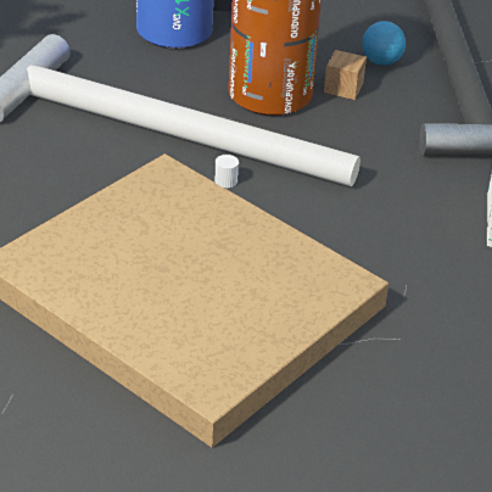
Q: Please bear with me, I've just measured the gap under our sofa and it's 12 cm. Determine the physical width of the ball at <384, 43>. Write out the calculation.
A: Distance ≈ 113.7 cm
Edge pixels: (364, 33), (402, 52)
Apparent size = √((402 - 364)² + (52 - 33)²) = 42 px
Focal length ≈ 1260 px
Real size = distance · apparent size / focal length = 113.7 · 42 / 1260 = 3.8 cm
